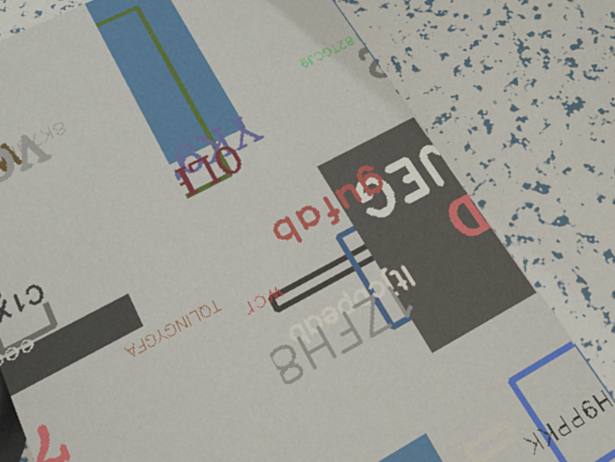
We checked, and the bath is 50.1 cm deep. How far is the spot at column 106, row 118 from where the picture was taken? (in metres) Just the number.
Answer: 0.209
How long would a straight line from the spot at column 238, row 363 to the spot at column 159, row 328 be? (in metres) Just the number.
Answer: 0.026
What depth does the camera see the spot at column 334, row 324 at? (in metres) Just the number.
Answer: 0.183
